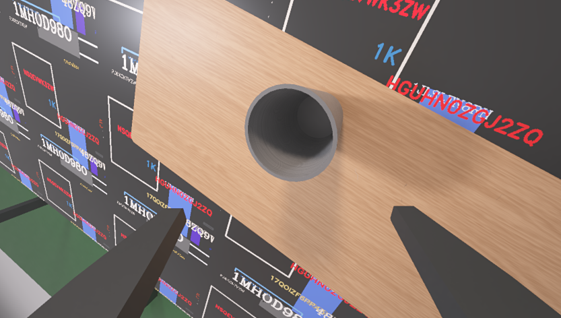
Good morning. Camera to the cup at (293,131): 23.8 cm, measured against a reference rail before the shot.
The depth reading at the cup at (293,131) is 23.8 cm.
